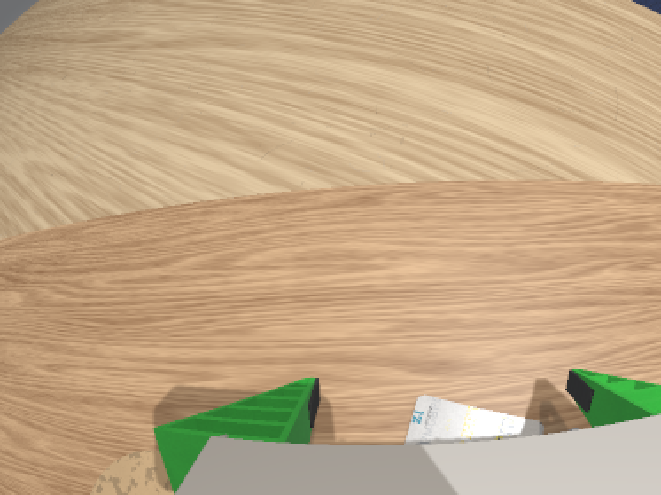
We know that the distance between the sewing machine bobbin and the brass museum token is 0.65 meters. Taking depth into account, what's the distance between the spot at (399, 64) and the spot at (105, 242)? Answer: 0.218 meters.
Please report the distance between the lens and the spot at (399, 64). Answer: 0.24 meters.
